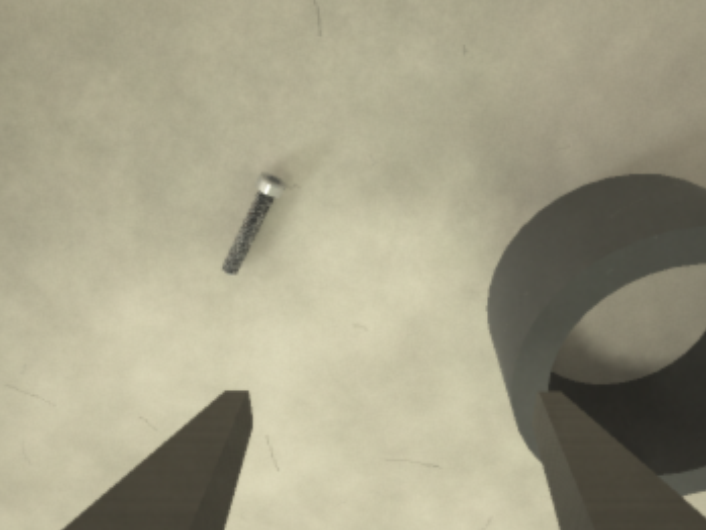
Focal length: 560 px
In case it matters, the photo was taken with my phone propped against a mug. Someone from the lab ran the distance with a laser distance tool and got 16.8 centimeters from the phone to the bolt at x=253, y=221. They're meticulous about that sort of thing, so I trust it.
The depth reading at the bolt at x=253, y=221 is 16.8 centimeters.
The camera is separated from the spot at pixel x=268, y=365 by 19.7 centimeters.
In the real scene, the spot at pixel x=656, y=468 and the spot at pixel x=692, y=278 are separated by 6.1 centimeters, point to point.
